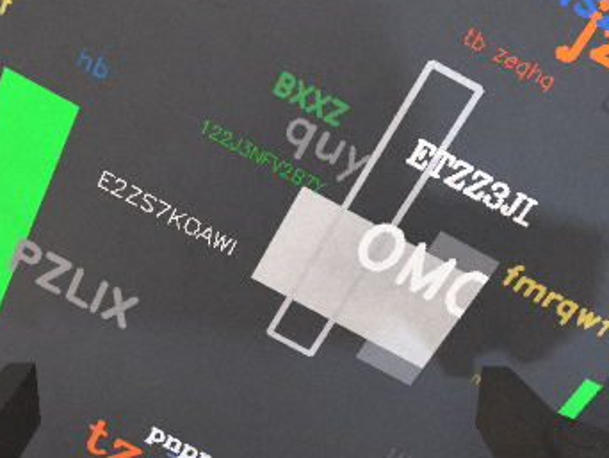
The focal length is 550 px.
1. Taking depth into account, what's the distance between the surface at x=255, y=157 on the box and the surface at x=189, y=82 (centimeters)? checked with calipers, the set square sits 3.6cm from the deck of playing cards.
Roughly 2cm.
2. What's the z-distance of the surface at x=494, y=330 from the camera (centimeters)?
Roughly 12.3cm.
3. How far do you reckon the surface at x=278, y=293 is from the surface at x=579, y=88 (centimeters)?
Roughly 7.2cm.
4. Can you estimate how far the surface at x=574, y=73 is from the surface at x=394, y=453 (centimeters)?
Roughly 9.2cm.
